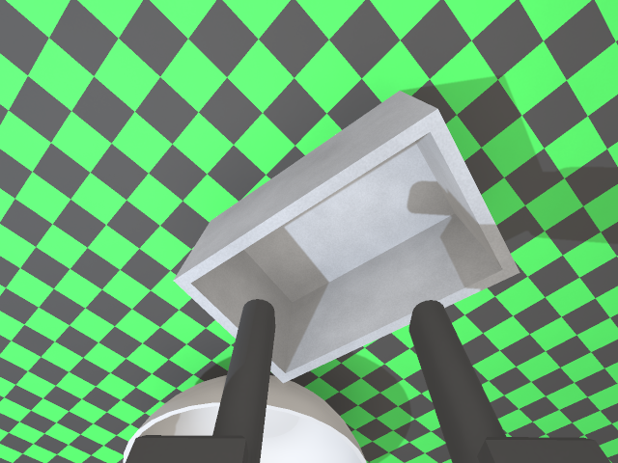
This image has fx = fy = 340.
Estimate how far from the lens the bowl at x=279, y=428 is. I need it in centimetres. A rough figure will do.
About 27 centimetres
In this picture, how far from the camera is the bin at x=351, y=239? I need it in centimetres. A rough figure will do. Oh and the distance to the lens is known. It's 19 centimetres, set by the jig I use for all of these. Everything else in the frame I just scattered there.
19 centimetres
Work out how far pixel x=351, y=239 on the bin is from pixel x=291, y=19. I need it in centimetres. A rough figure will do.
About 11 centimetres
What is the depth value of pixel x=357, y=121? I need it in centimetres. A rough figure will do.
About 16 centimetres
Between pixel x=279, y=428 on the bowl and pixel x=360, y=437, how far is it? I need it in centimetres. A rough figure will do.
About 7 centimetres
